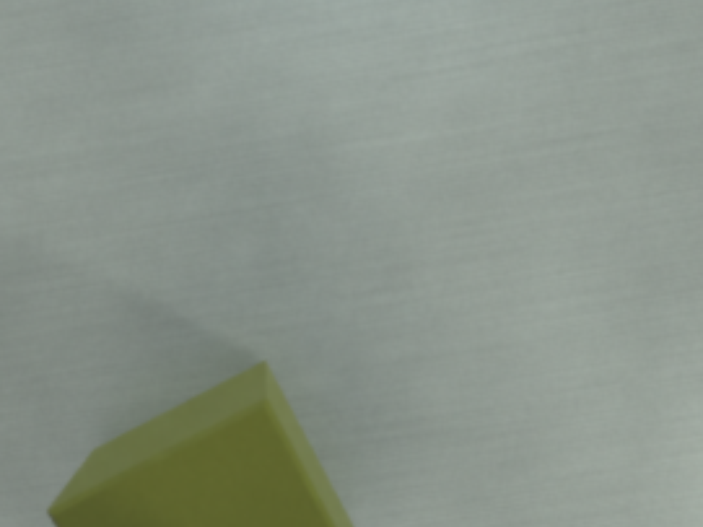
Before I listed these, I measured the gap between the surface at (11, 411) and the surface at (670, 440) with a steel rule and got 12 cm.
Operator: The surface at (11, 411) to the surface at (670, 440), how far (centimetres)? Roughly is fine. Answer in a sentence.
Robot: From the surface at (11, 411) to the surface at (670, 440) it is 12 cm.
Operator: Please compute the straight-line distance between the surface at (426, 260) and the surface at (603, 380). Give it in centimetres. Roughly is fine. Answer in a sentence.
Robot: The Euclidean distance from the surface at (426, 260) to the surface at (603, 380) measures 4 cm.
